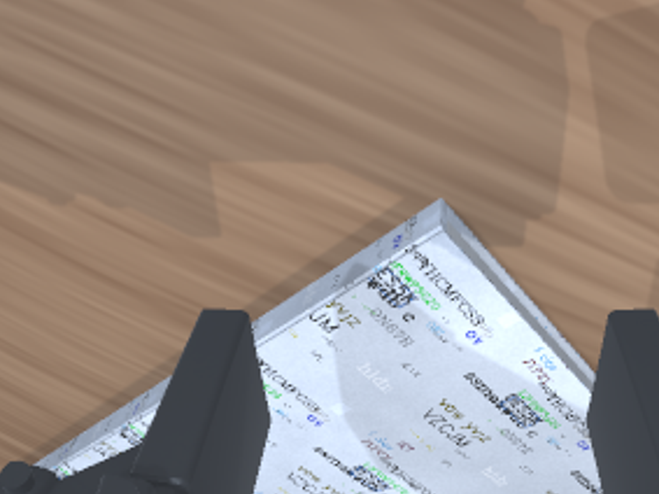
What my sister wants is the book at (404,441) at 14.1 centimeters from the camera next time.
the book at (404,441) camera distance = 16.3 centimeters
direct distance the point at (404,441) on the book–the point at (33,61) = 13 centimeters
